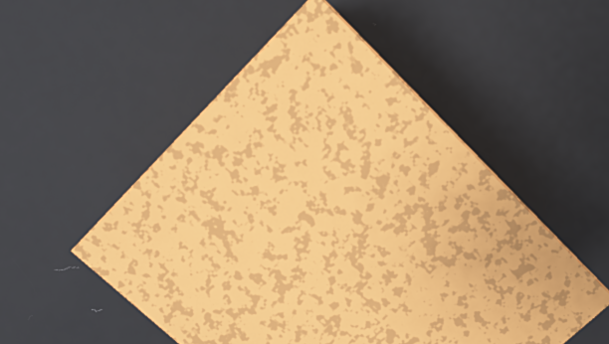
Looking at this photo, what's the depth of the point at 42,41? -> Roughly 207 mm
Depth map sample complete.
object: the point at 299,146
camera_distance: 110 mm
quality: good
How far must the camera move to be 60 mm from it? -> 50 mm
